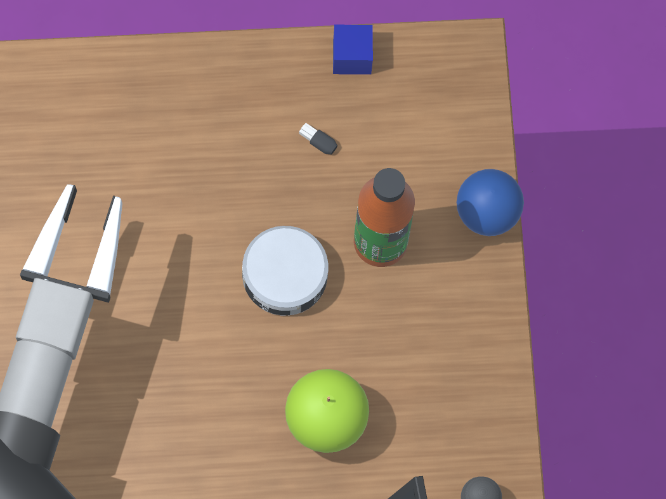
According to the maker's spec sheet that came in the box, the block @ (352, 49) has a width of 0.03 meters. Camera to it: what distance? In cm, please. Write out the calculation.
Real span = 3.0 cm (from the question)
Edges: (333, 49), (372, 49)
Span in the image = 372 - 333 = 39 px
Focal length ≈ 3000 px
Distance = focal length * real span / span in the image = 3000 * 3.0 / 39 = 230.8 cm
